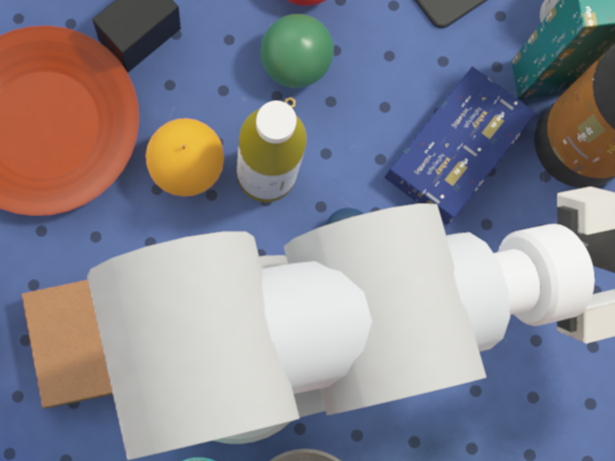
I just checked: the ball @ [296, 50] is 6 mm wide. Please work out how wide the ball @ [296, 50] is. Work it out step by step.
6 mm can't be right, so I'll go by the picture.
Depth ~ 94.4 cm
Opposite edges: (261, 50), (333, 50)
Span in the image = 333 - 261 = 72 px
Focal length ~ 1050 px
True span = depth * span in the image / focal length = 94.4 * 72 / 1050 = 6.5 cm
